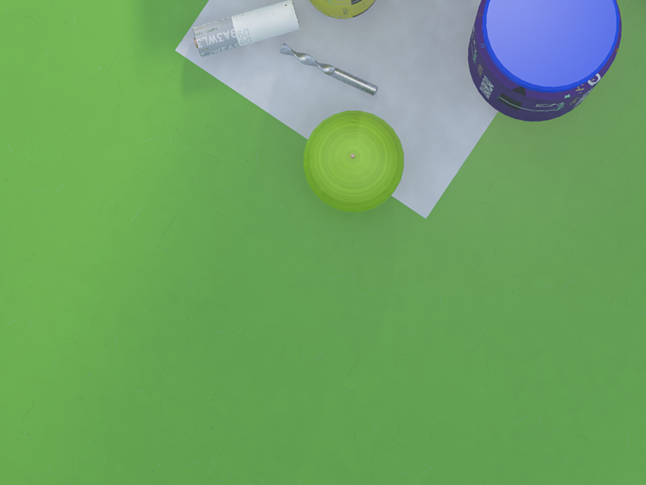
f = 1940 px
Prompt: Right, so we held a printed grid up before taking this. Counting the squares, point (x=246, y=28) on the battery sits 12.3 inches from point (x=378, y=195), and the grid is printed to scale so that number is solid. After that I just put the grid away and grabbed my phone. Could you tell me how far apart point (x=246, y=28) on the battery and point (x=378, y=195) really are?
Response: 12.3 inches.

